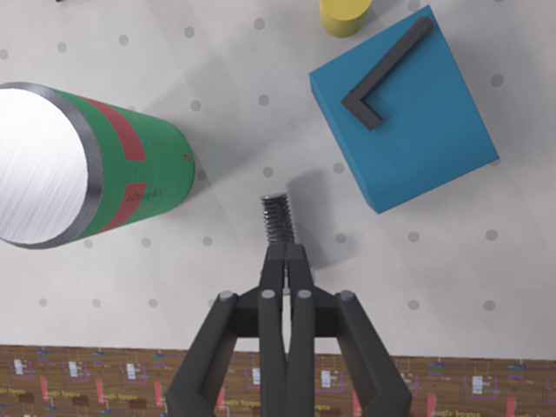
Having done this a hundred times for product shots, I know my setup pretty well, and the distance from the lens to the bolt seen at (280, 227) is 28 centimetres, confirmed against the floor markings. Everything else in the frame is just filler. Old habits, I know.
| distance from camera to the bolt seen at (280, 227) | 28 centimetres. |
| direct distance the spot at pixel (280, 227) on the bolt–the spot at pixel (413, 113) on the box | 13.7 centimetres. |
